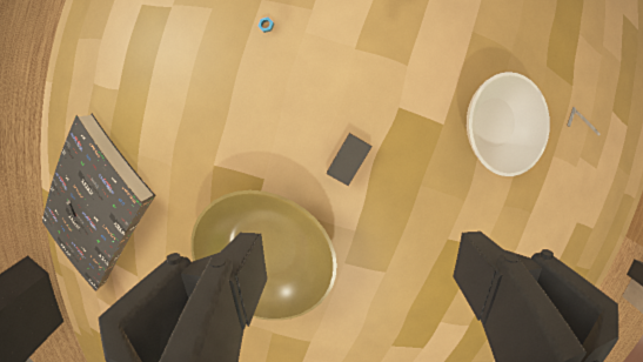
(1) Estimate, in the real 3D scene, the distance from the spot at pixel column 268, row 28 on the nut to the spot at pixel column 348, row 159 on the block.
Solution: Looks like 141 mm.
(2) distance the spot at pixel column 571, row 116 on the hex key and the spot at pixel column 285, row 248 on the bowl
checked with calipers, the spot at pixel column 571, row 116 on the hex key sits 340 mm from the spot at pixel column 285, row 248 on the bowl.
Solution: Using the given value, 340 mm.
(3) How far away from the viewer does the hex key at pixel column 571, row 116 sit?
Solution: The camera is 210 mm from the hex key at pixel column 571, row 116.
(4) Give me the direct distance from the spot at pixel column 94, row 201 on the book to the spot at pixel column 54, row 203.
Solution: Straight line: 97 mm.
